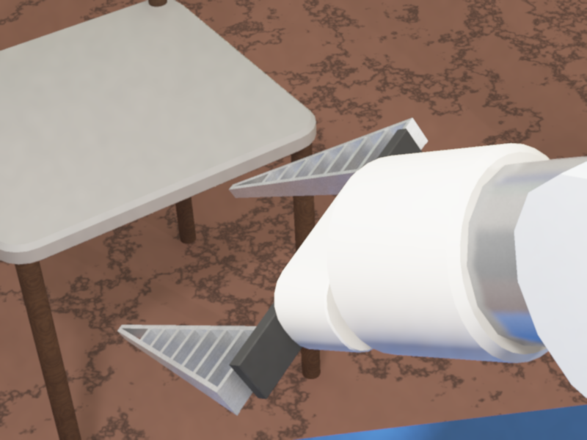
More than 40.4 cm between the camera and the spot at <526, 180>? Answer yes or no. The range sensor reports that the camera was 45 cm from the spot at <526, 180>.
yes

